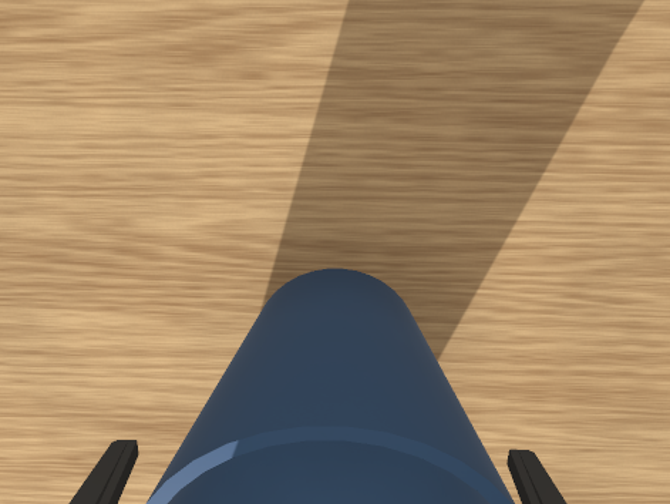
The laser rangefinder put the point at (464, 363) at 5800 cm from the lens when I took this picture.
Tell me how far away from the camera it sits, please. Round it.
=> About 21 cm, going by the photo. Is 5800 cm a typo?
